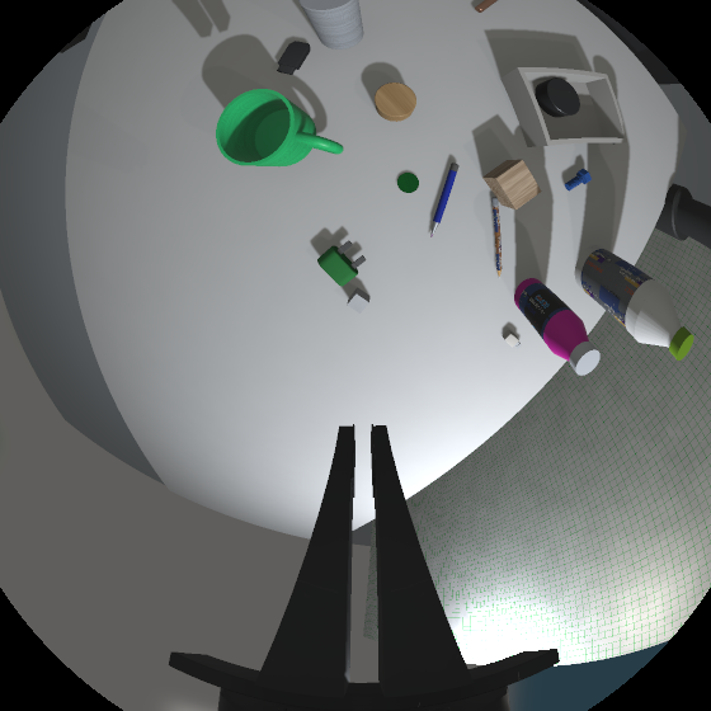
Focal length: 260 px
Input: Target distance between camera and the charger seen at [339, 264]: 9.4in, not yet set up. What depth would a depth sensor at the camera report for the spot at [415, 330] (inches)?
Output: 13in
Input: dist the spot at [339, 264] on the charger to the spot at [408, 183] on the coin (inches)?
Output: 4.4in
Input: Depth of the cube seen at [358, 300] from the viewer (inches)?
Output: 11.5in
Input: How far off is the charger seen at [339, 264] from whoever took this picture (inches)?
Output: 10.4in
